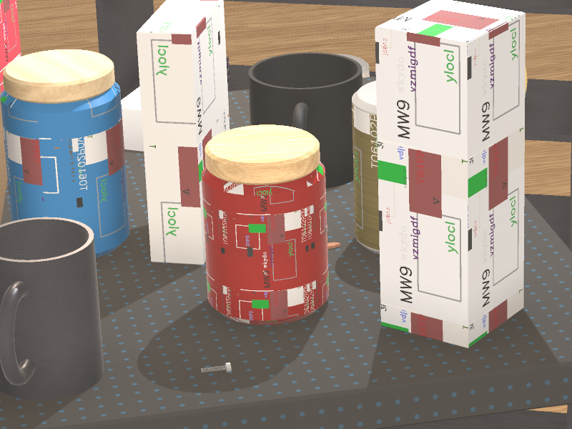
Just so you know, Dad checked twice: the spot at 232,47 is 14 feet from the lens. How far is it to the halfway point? 7 feet
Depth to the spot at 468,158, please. about 4.3 feet
